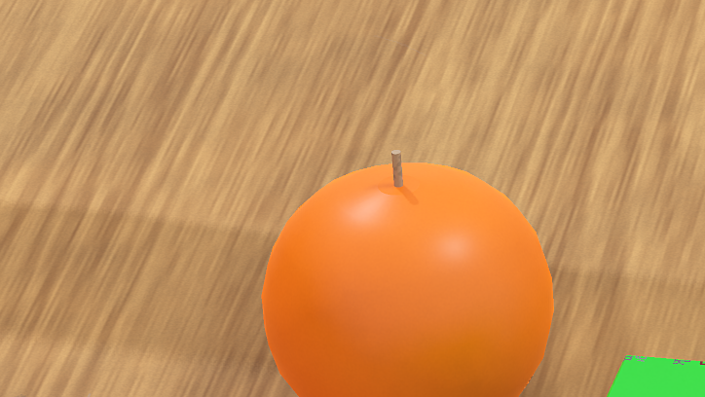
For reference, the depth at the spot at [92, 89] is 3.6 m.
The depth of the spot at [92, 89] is 3.6 m.
